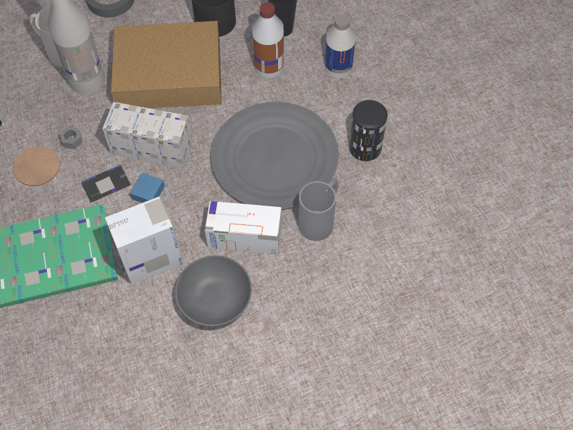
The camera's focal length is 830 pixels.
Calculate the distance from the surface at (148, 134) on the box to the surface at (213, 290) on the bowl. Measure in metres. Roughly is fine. 0.3 metres
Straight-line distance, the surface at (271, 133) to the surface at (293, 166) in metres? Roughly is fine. 0.1 metres
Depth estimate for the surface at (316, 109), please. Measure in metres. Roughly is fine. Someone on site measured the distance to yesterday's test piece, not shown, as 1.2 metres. 1.7 metres
